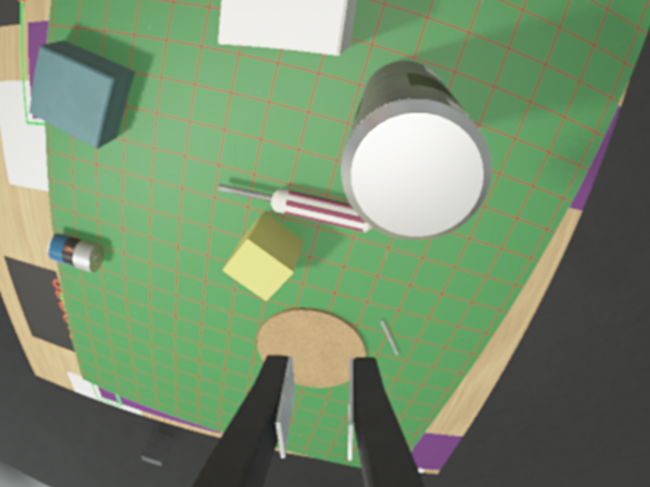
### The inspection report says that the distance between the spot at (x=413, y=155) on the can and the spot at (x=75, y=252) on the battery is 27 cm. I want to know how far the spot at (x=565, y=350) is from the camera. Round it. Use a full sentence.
The spot at (x=565, y=350) sits 130 cm from the camera.

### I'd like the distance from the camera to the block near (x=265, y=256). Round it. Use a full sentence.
The range from the camera to the block near (x=265, y=256) is 24 cm.

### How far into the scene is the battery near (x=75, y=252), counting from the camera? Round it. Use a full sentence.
The depth of the battery near (x=75, y=252) is 28 cm.

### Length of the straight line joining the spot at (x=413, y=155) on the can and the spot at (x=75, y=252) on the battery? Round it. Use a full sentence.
Measured point to point, the spot at (x=413, y=155) on the can and the spot at (x=75, y=252) on the battery are 27 cm apart.

